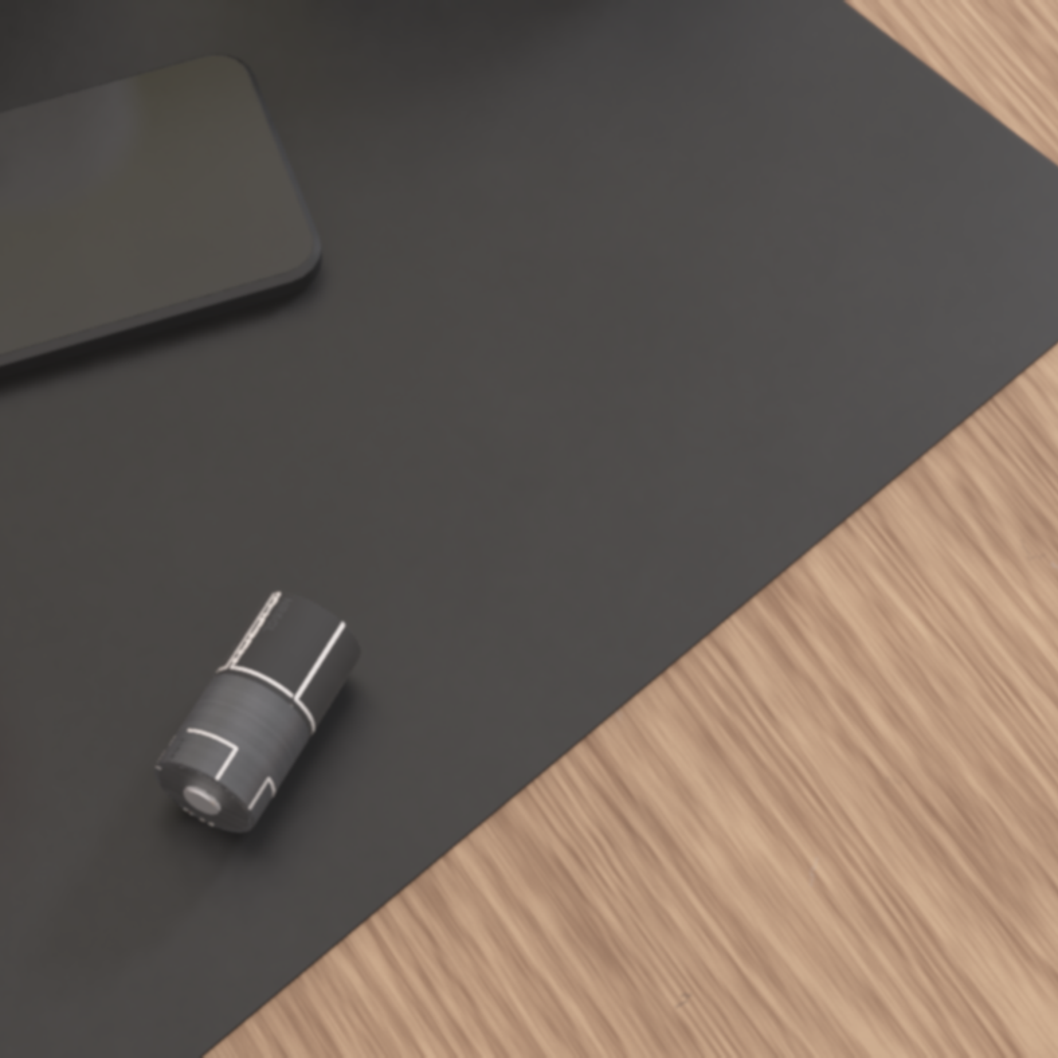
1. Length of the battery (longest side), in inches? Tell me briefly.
Roughly 2 inches.
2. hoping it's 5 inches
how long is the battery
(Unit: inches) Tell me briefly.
It measures roughly 2 inches.
